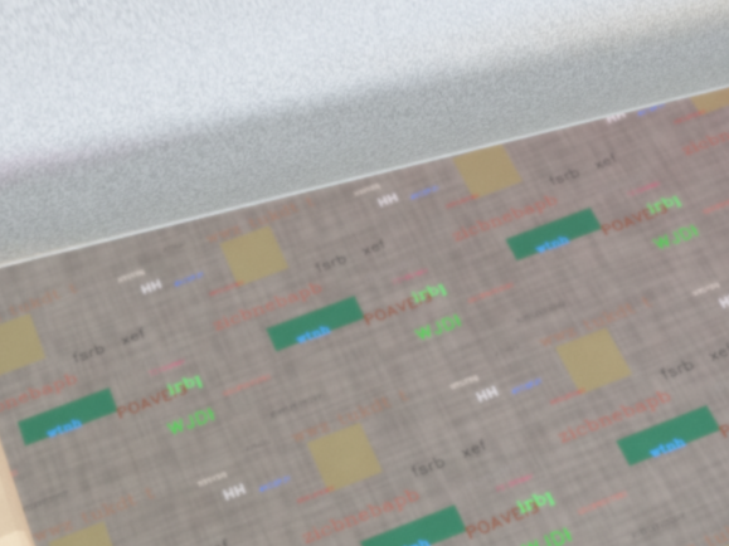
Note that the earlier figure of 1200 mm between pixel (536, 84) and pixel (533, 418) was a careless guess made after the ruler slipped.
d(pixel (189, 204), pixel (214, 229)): 1372 mm
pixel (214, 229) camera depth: 1610 mm
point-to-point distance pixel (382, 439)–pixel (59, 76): 1271 mm
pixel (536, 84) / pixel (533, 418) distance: 1228 mm
